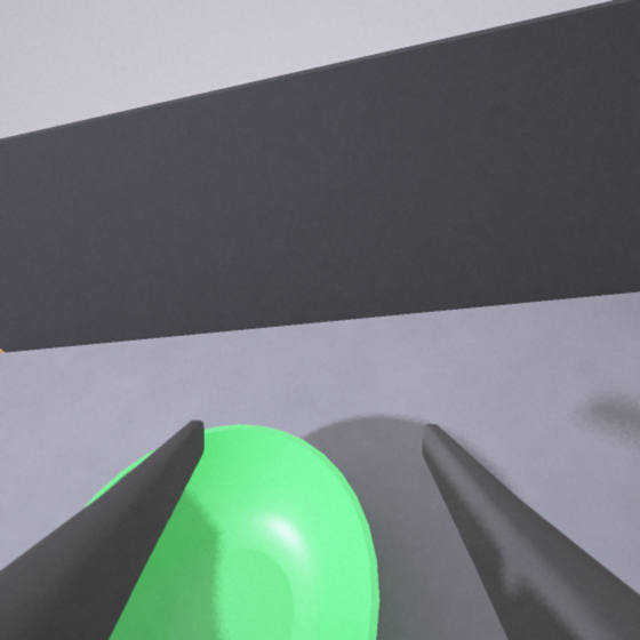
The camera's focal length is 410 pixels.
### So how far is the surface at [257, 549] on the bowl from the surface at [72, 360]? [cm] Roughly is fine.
29

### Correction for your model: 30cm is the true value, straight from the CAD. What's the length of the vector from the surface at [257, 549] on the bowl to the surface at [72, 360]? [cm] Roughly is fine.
30

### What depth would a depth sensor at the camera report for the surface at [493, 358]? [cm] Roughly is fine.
31

